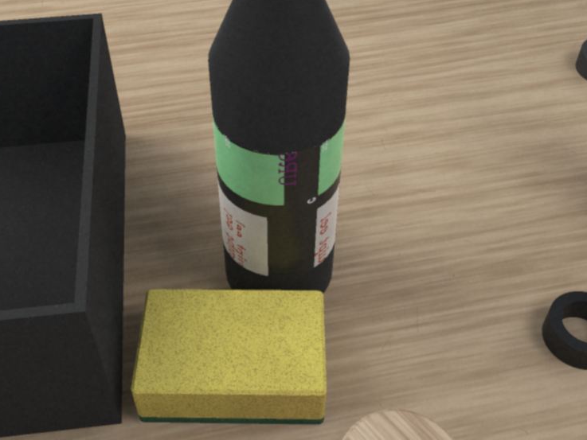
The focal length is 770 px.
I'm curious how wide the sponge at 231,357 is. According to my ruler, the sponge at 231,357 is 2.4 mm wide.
About 111 mm, going by the photo. Is 2.4 mm a typo?

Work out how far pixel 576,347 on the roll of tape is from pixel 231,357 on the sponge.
215 mm

